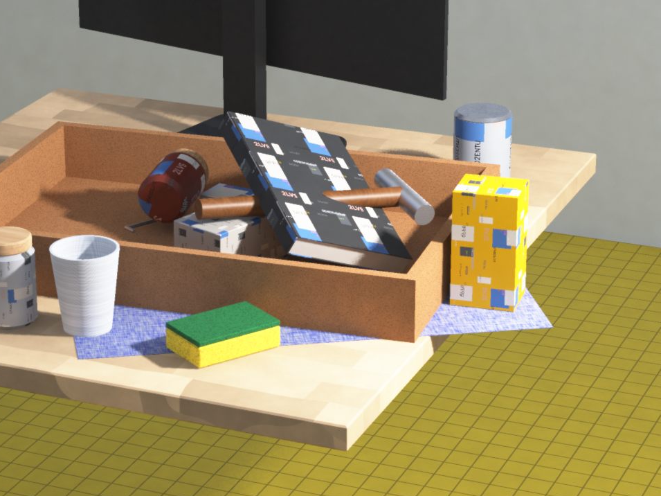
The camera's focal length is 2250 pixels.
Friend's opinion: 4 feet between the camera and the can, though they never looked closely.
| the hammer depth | 9 feet |
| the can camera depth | 9 feet |
